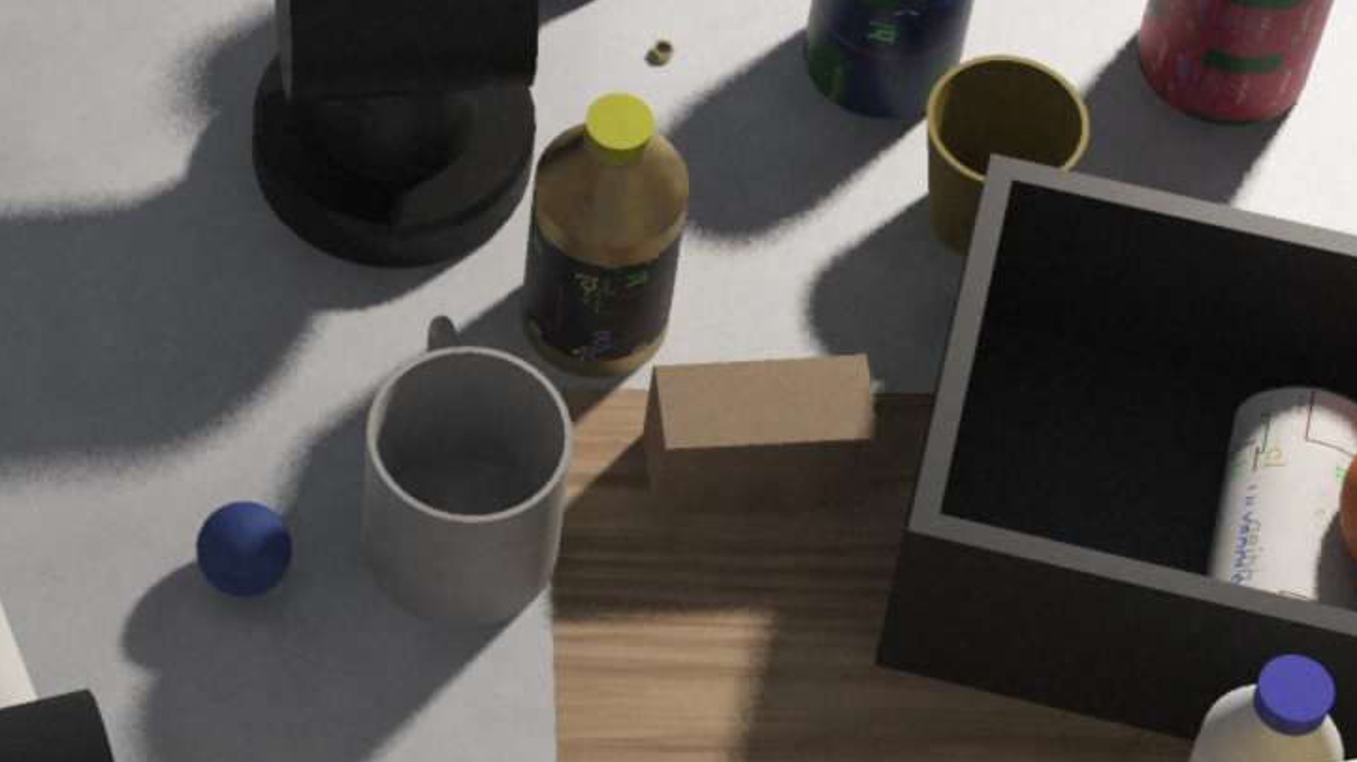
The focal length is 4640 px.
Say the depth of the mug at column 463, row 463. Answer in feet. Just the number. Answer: 6.9
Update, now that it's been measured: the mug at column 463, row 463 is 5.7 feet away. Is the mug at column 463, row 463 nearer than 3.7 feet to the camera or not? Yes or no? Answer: No
